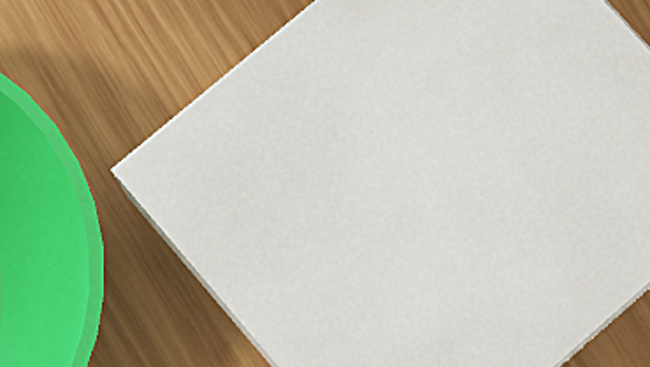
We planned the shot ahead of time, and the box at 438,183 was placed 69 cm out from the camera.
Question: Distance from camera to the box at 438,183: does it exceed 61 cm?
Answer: yes

